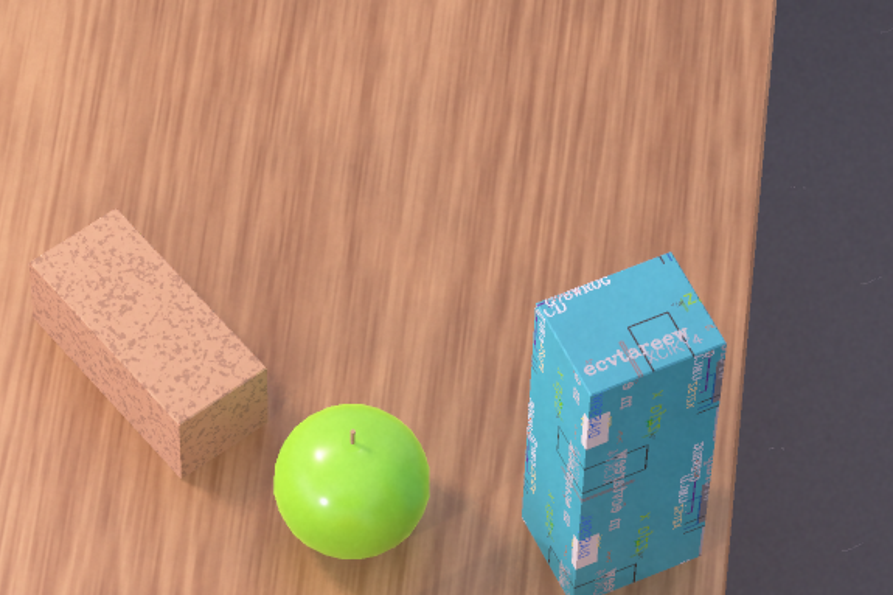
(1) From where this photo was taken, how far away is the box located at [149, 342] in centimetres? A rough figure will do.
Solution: 271 centimeters from the camera.
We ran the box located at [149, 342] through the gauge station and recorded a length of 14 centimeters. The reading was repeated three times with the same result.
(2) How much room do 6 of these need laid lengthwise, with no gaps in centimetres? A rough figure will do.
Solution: It works out to 84 centimeters.
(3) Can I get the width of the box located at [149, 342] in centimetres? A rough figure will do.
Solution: 7 centimeters
